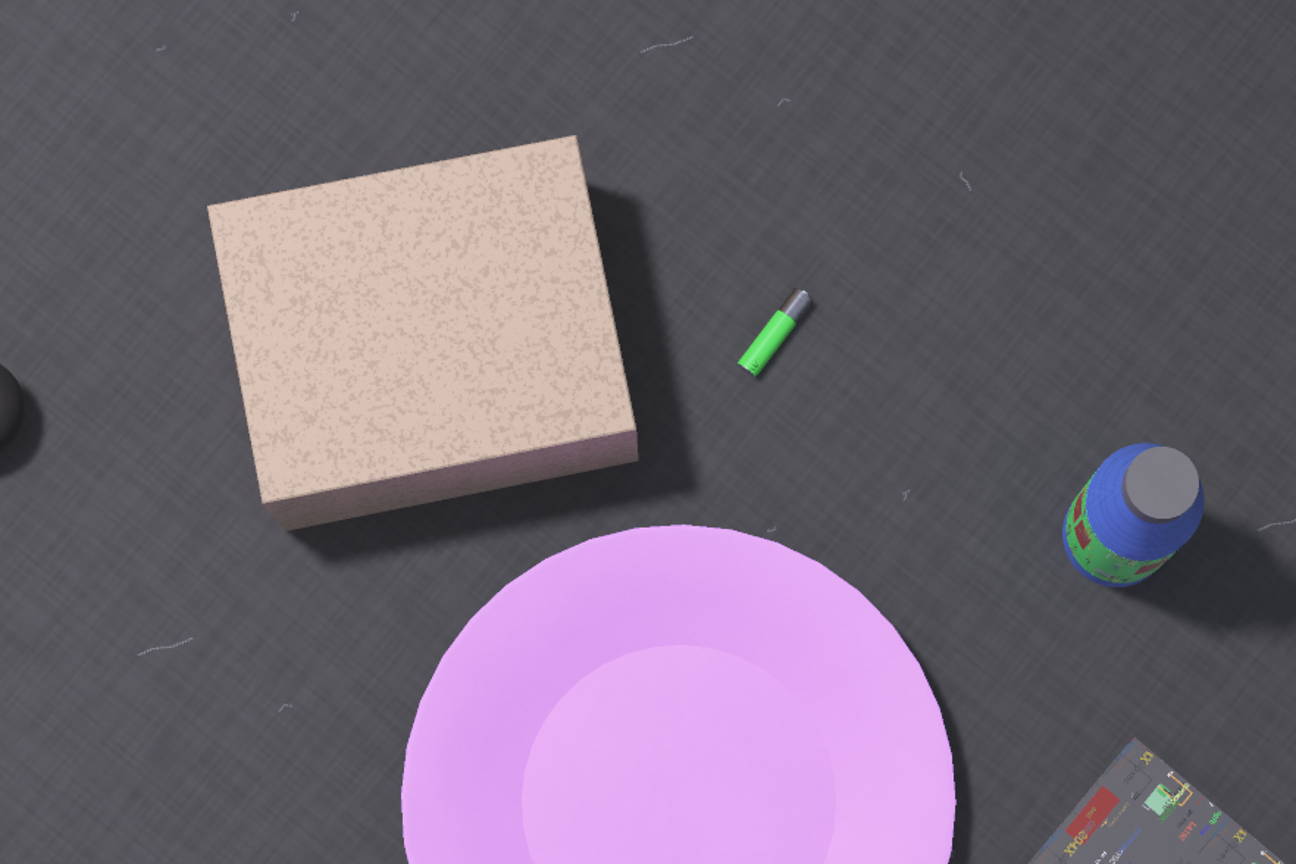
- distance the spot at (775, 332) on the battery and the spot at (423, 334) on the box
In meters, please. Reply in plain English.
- Just about 0.17 metres.
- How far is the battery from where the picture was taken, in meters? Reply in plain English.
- 1.42 metres or so.
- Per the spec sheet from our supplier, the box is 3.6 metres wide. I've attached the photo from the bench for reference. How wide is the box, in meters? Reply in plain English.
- Roughly 0.16 metres. The 3.6 metres figure must have the wrong number or unit.
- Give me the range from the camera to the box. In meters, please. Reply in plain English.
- Looks like 1.35 metres.
